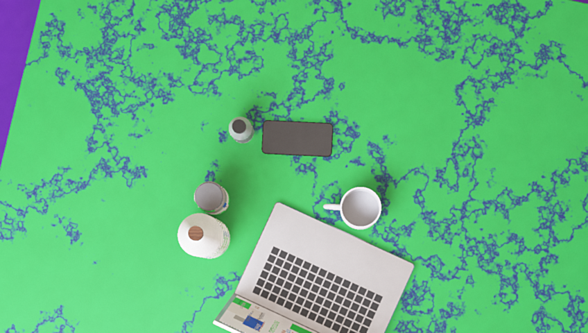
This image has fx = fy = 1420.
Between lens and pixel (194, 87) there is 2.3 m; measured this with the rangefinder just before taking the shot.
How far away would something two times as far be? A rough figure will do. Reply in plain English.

Going by the figure you gave, it's 4.6 m.

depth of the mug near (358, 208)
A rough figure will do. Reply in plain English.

2.3 m.

